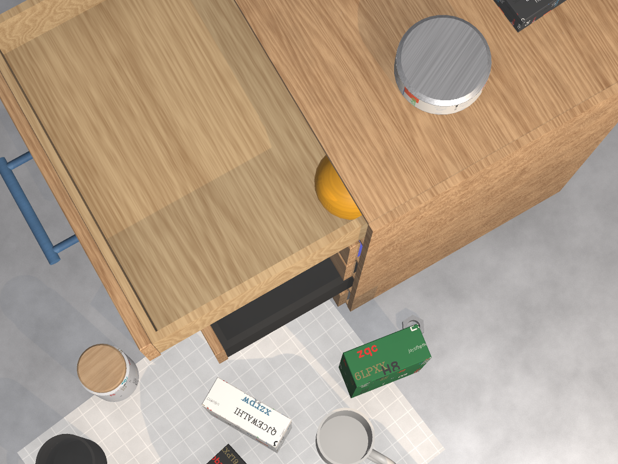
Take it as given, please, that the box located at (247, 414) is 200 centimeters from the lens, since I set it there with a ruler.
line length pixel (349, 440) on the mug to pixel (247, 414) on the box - 28 centimeters.
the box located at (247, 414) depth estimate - 200 centimeters.
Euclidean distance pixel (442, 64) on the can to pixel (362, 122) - 12 centimeters.
